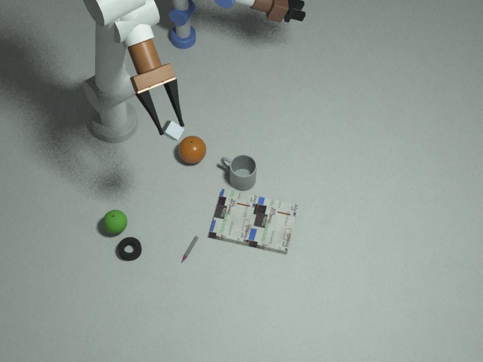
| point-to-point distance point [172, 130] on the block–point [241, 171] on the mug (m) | 0.43 |
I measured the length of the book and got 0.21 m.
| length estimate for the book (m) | 0.21 |
